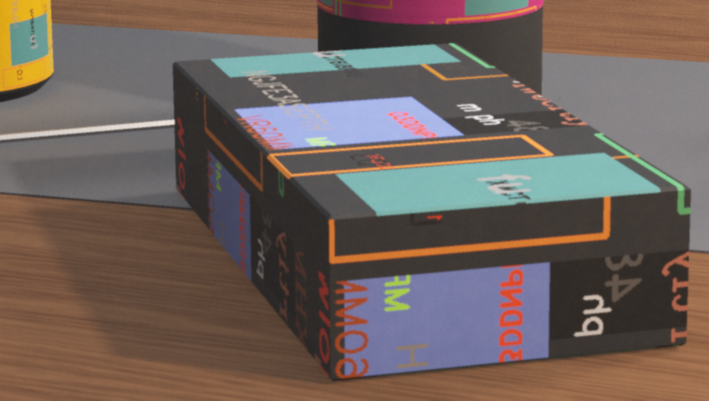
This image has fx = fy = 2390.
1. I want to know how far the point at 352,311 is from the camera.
About 55.5 centimeters
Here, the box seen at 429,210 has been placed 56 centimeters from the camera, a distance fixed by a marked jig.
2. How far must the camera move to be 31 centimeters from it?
25 centimeters
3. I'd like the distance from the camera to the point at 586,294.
About 57.7 centimeters
